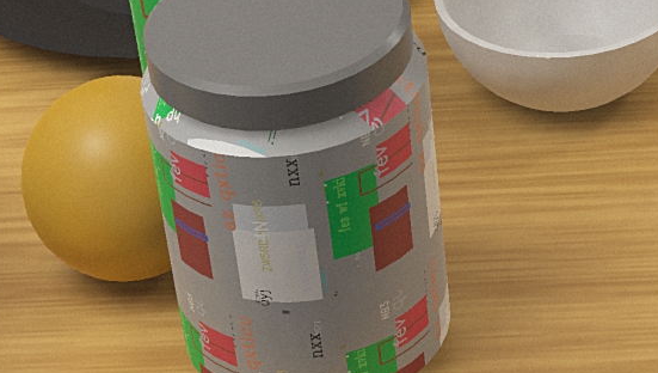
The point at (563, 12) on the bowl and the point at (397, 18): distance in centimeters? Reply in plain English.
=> The 3D distance between the point at (563, 12) on the bowl and the point at (397, 18) comes to 20.9 centimetres.
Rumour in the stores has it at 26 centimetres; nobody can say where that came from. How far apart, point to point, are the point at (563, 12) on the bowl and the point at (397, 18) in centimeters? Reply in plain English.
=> A straight line from the point at (563, 12) on the bowl to the point at (397, 18) would be 20.9 centimetres long.
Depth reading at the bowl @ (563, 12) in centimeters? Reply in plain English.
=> The depth at the bowl @ (563, 12) is 85.2 centimetres.
